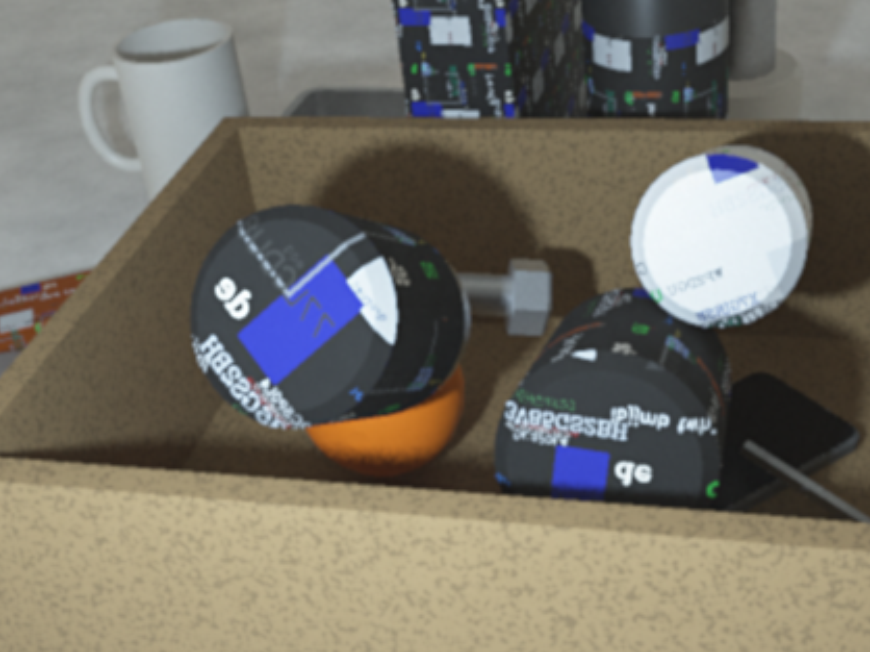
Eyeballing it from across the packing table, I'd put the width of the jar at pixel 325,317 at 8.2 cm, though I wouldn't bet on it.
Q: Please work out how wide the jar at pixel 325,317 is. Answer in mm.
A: Something like 78 millimeters.
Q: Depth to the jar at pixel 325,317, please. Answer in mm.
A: It's about 497 millimeters away.
